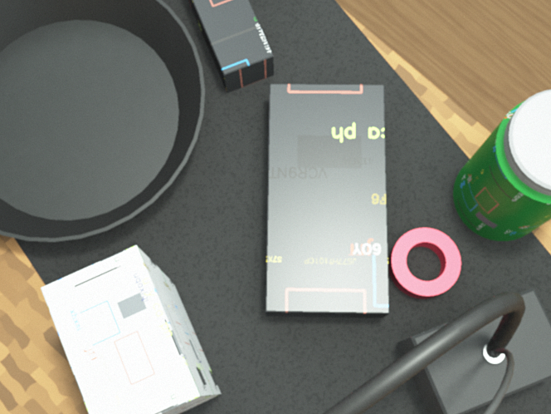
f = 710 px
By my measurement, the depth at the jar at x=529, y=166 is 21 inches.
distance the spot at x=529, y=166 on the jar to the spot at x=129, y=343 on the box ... 12.6 inches
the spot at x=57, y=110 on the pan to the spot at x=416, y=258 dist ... 15.5 inches
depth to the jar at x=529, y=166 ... 21 inches
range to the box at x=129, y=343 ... 19.1 inches
